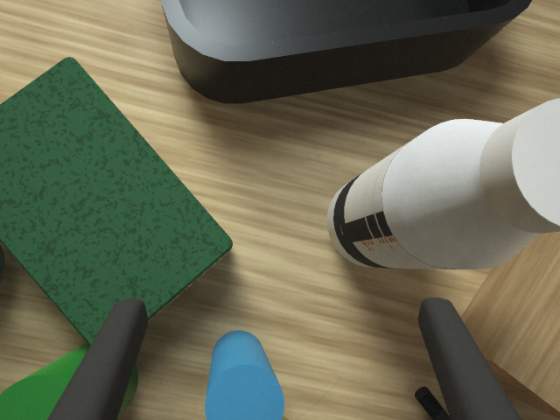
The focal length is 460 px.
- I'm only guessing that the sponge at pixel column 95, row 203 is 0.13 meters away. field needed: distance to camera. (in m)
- ~0.192 meters
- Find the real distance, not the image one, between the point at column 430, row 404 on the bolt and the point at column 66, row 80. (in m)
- ~0.226 meters
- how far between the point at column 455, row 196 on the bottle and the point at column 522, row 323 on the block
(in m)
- ~0.112 meters
